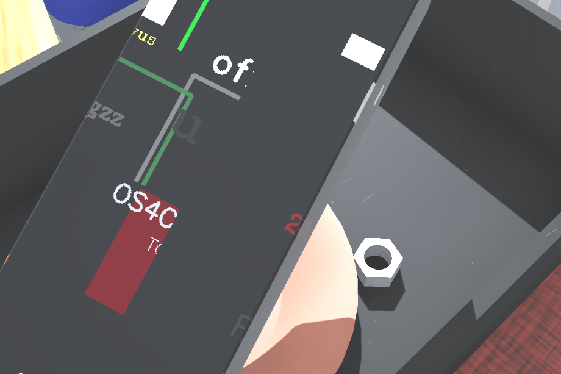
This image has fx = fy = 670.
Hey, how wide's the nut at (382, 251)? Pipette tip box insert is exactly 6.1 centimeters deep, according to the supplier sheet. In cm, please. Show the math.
Distance ≈ 29.8 cm
Edge pixels: (354, 262), (401, 262)
Size in the image = 401 − 354 = 47 px
Real size = distance × size in the image / focal length = 29.8 × 47 / 670 = 2.1 cm
